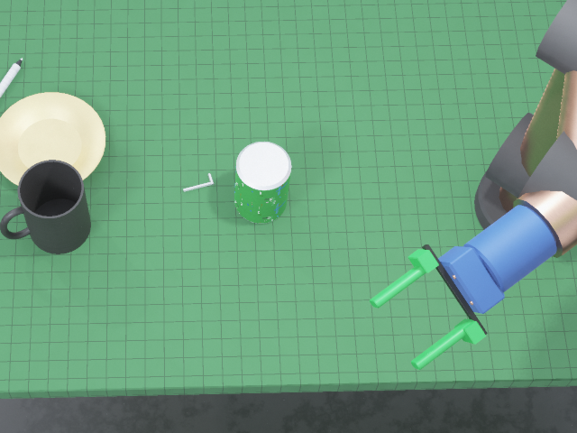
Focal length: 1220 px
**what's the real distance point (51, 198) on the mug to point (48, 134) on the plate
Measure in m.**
Around 0.11 m

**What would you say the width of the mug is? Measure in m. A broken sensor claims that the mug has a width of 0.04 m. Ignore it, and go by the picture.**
Around 0.1 m

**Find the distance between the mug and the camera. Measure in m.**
Around 1.72 m

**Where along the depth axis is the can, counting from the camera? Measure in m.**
Around 1.61 m

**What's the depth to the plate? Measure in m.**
Around 1.77 m

